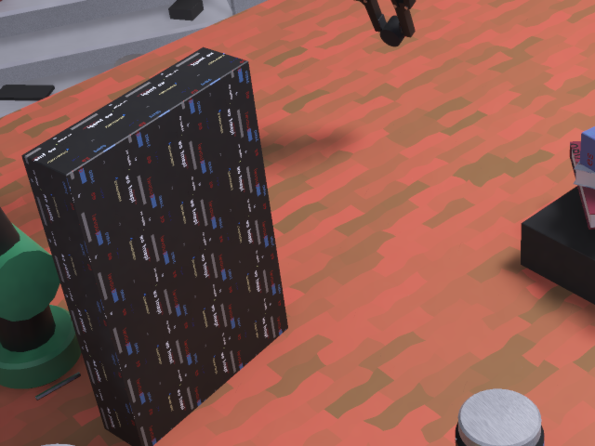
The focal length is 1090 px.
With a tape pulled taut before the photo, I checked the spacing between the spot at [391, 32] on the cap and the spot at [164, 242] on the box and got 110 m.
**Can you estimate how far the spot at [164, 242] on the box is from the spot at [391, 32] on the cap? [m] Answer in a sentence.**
About 0.48 m, going by the photo. Is 110 m a typo?

